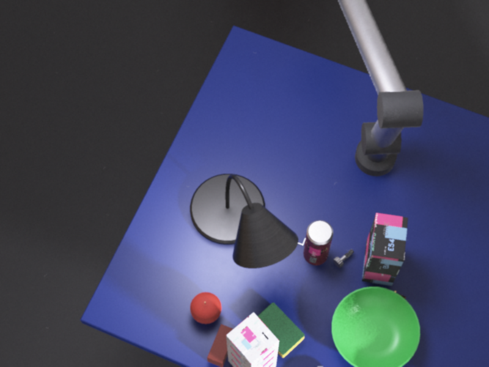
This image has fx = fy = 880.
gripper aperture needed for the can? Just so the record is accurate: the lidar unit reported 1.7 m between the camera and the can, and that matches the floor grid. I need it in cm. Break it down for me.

Distance = 170.0 cm (from the question)
Endpoints: (305, 240), (330, 245)
Span in pixels = sqrt((330 - 305)**2 + (245 - 240)**2) = 25 px
Real span = distance * span in pixels / focal length = 170.0 * 25 / 880 = 4.8 cm
